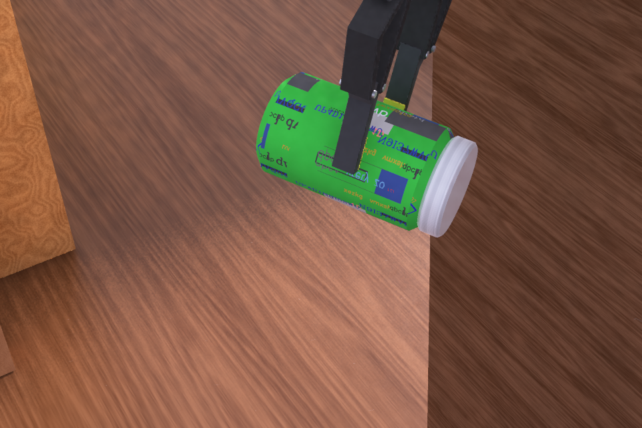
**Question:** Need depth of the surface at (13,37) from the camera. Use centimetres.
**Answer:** 172.8

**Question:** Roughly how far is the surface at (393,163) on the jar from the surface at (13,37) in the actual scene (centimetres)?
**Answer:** 124.1

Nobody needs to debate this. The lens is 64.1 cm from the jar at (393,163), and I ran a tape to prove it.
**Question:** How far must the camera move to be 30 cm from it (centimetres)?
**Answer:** 34.1

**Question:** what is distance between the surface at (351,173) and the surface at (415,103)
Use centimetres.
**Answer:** 173.2

